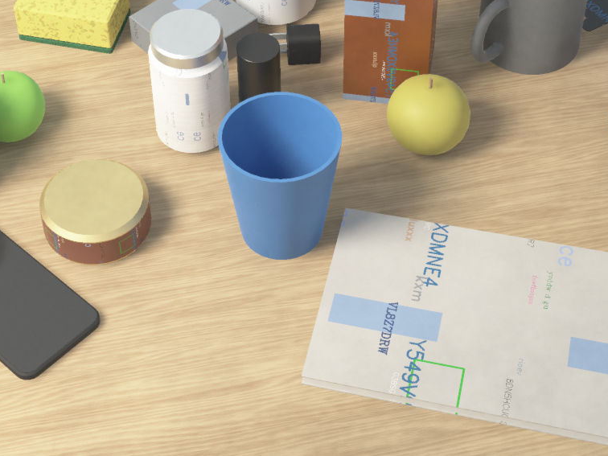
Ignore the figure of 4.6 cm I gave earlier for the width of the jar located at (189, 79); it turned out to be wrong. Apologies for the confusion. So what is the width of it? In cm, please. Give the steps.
Depth ≈ 118.6 cm
Edge pixels: (152, 84), (228, 77)
Size in pixels = √((228 - 152)² + (84 - 77)²) = 76 px
Focal length ≈ 1510 px
True size = depth · size in pixels / focal length = 118.6 · 76 / 1510 = 6.0 cm
